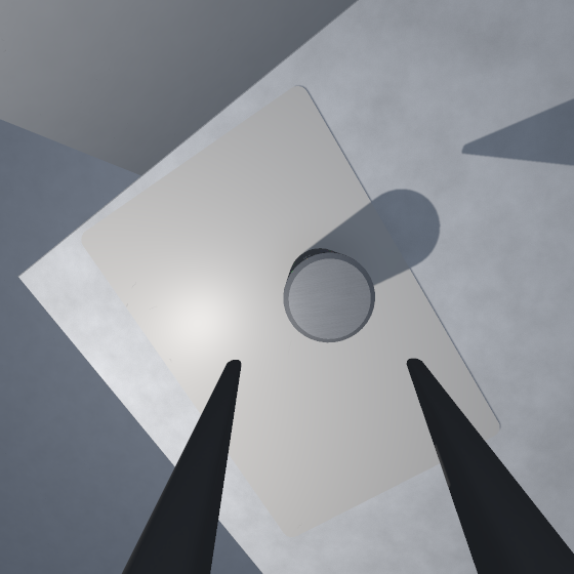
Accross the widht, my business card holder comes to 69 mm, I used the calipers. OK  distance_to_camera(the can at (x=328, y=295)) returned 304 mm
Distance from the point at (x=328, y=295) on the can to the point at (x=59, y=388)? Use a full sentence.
Measured point to point, the point at (x=328, y=295) on the can and the point at (x=59, y=388) are 1821 mm apart.
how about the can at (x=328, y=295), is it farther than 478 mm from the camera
no
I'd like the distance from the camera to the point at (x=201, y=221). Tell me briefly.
The point at (x=201, y=221) is at a depth of 462 mm.
